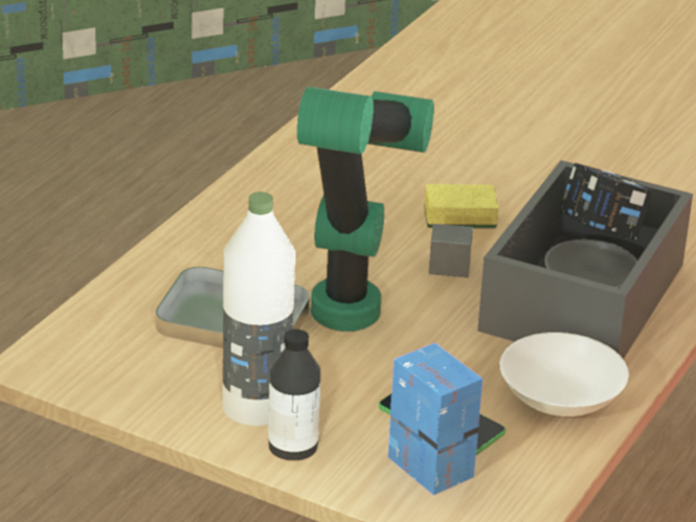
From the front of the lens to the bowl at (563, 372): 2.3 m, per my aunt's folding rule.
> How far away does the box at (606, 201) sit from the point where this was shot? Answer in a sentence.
That's 2.4 m.
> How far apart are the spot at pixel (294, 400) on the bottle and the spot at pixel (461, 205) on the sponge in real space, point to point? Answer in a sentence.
I get 0.5 m.
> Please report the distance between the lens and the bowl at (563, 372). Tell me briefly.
2.3 m from the camera.
